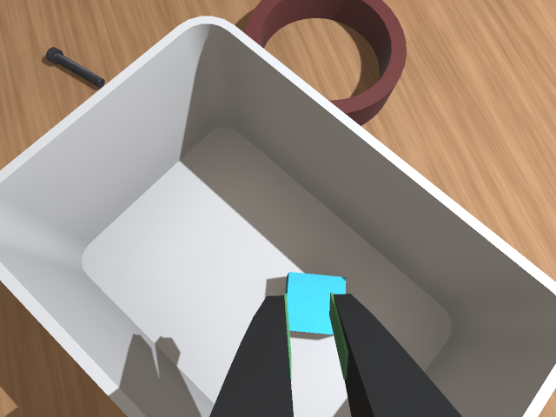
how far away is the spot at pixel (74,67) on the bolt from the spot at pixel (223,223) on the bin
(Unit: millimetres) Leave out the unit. 130
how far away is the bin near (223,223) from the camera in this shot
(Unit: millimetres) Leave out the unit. 220
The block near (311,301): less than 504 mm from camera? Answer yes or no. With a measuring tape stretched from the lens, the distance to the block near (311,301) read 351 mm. Yes.
